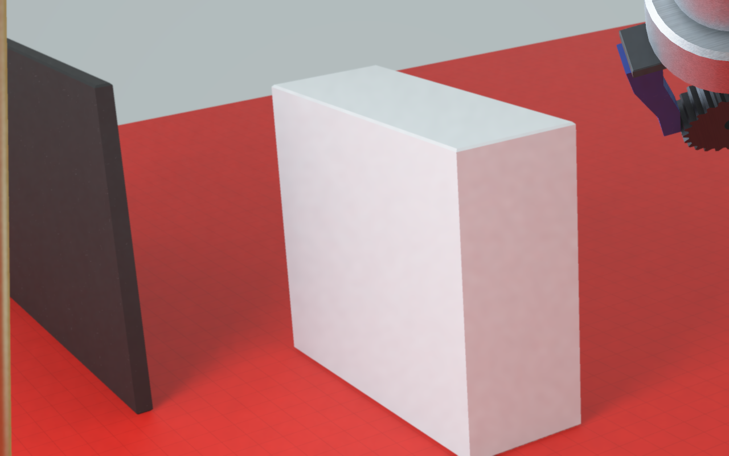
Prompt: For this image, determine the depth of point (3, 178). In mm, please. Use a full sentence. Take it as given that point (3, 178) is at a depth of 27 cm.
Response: Point (3, 178) is at a depth of 270mm.

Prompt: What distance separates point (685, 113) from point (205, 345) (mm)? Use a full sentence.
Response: The straight-line distance between point (685, 113) and point (205, 345) is 2333mm.

